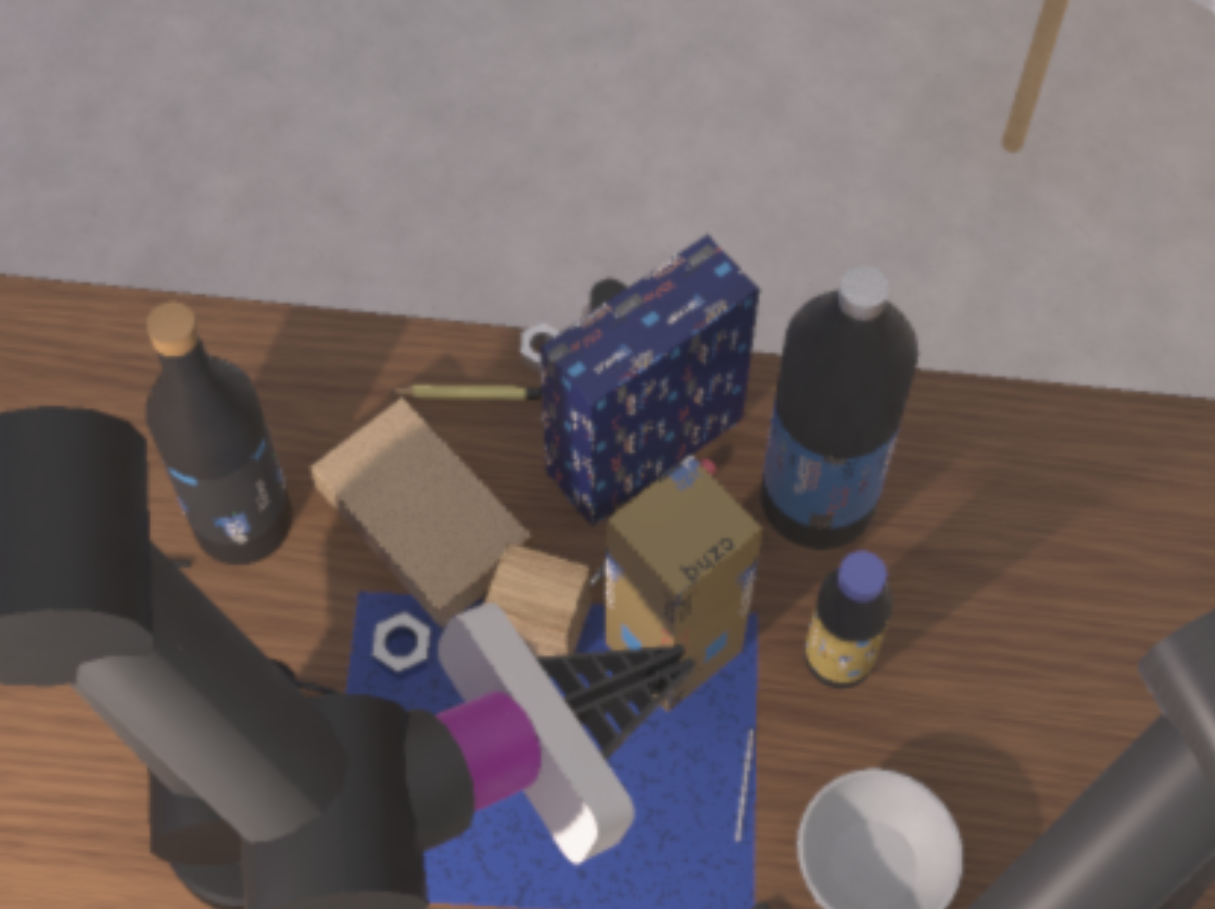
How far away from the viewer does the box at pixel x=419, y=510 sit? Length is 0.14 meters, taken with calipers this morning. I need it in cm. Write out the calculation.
Actual size = 14.0 cm (your figure)
Endpoints: (354, 433), (491, 587)
Size in pixels = sqrt((491 - 354)^2 + (587 - 433)^2) = 206 px
Focal length: about 2000 px
Distance from the camera = focal length * actual size / size in pixels = 2000 * 14.0 / 206 = 135.9 cm
